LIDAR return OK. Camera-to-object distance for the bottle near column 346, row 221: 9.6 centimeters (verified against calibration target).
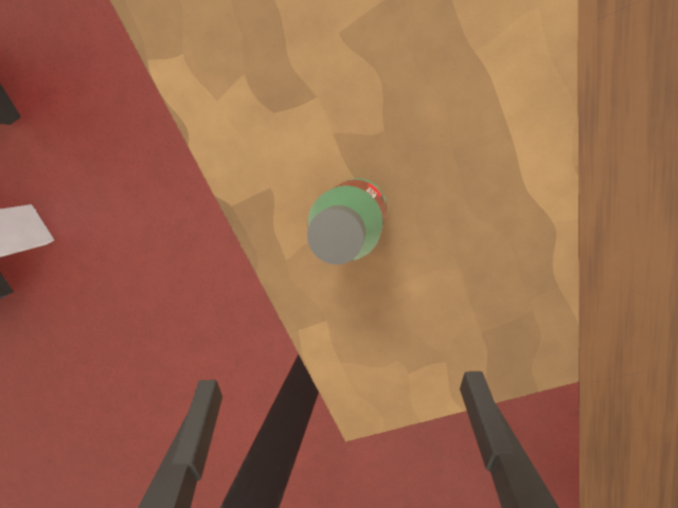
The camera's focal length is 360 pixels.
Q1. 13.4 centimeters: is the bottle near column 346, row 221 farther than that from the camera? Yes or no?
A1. no

